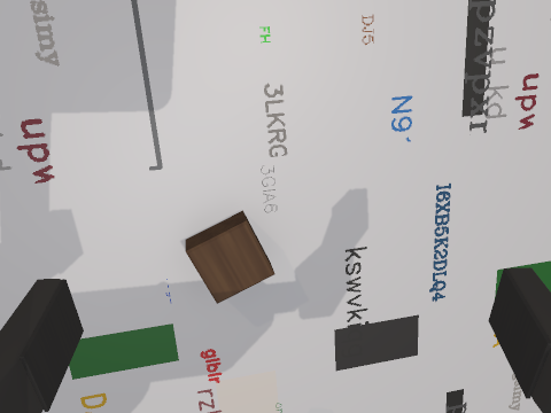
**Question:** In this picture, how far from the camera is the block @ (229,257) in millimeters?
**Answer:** 183 millimeters

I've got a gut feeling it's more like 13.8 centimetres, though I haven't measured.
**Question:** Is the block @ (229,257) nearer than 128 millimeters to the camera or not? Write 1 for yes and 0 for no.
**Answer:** 0

